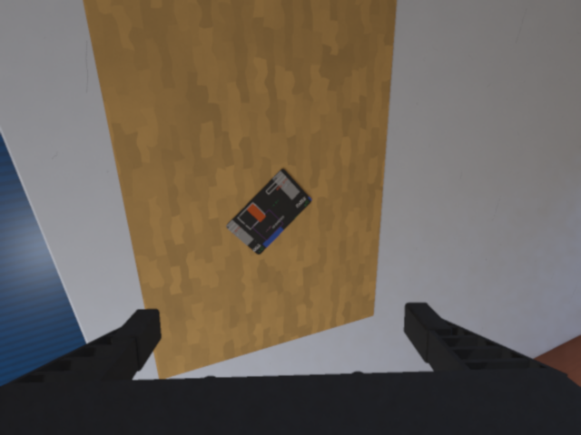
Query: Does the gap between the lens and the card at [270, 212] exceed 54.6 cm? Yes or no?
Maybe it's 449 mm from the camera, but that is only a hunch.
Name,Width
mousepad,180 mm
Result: no
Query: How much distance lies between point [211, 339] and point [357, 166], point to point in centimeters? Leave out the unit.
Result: 25.8
